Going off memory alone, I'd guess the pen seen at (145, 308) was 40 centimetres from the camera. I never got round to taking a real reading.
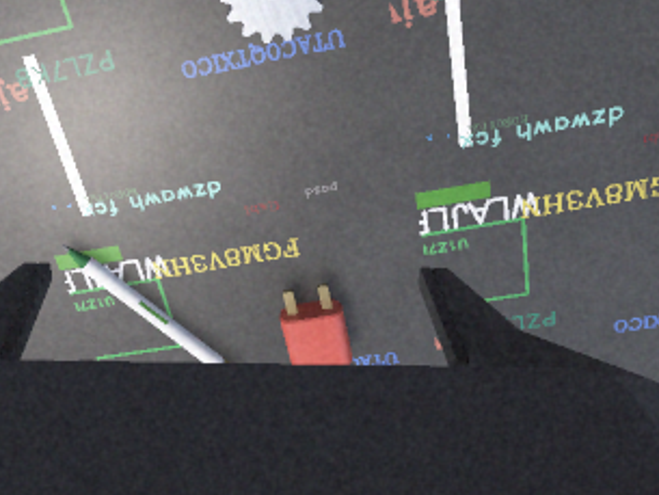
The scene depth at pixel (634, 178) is 42.9 centimetres.
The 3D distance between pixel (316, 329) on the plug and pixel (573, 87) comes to 20.5 centimetres.
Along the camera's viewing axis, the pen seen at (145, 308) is 44.5 centimetres out.
